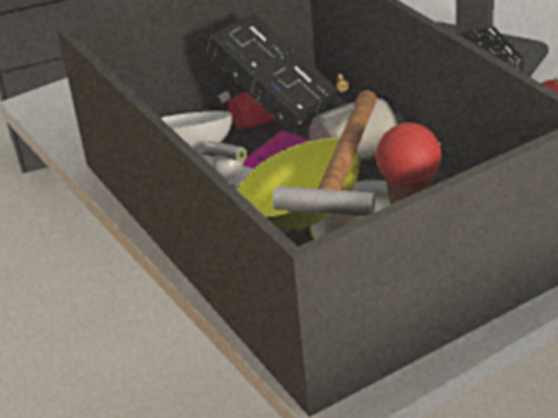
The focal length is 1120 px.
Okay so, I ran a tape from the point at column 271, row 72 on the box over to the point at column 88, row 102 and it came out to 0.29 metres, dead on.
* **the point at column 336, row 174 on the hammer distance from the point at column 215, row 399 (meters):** 1.49
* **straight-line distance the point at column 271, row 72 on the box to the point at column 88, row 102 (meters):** 0.29
